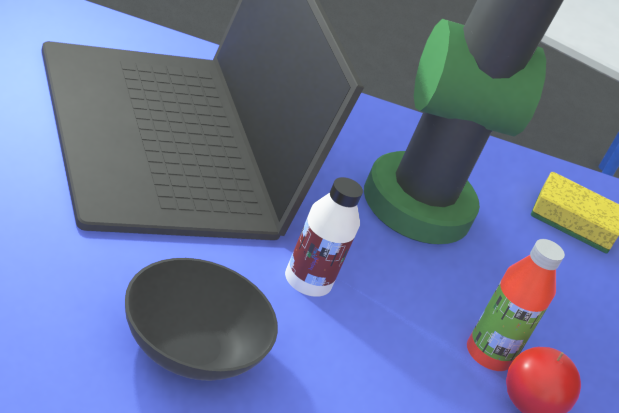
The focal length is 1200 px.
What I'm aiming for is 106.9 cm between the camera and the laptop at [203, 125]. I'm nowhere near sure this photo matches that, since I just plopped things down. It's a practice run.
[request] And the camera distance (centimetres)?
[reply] Somewhere near 136 cm.
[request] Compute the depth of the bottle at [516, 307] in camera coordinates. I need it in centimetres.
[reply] Its depth is about 116.4 cm.
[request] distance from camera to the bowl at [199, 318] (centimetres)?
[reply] 112.9 cm from the camera.
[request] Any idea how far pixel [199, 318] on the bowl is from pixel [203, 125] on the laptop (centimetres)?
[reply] Roughly 30.4 cm.
